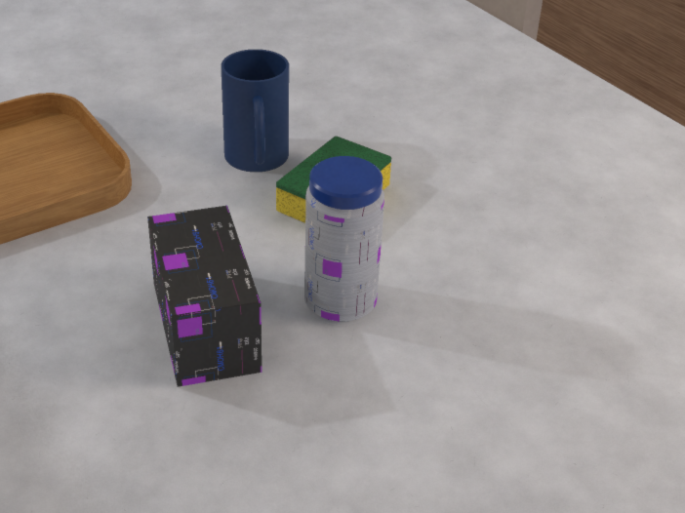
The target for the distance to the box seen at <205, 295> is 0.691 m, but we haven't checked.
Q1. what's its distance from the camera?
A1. approximately 0.815 m

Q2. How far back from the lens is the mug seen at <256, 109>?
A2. approximately 1.016 m

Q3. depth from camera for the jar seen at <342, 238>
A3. approximately 0.848 m

